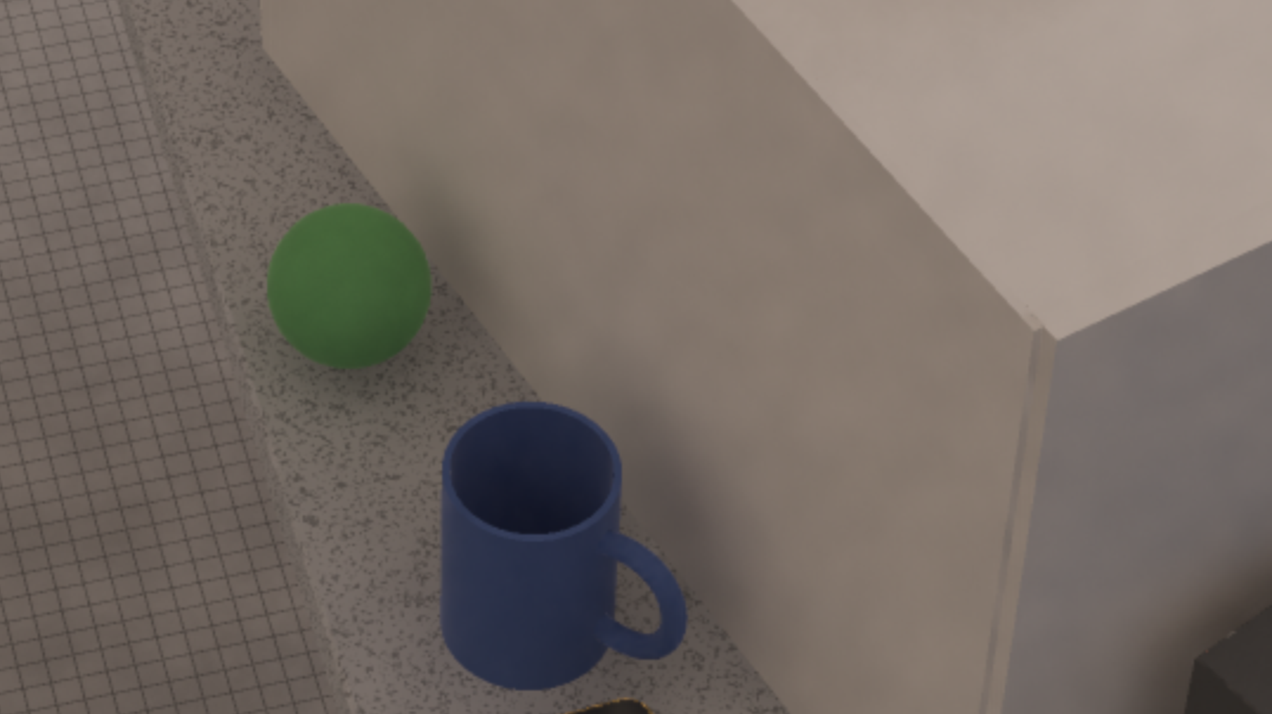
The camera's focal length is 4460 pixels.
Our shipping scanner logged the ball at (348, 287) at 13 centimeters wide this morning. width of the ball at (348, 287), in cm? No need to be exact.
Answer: You said it's 13 centimeters.
